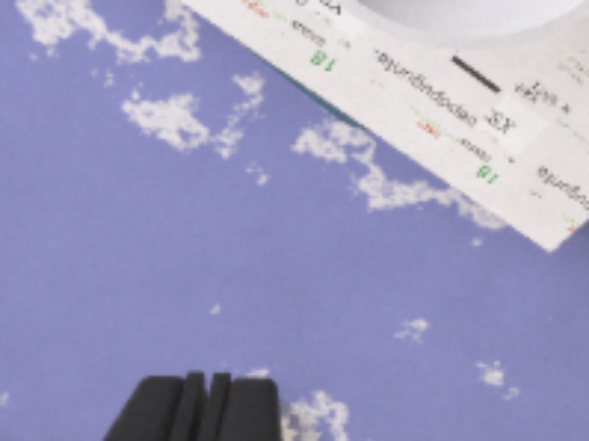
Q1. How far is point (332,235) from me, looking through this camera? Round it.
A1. Roughly 45 cm

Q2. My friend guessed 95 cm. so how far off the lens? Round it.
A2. Roughly 45 cm

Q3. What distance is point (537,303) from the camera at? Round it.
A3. Roughly 46 cm

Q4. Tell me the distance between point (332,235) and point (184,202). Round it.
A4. Roughly 5 cm

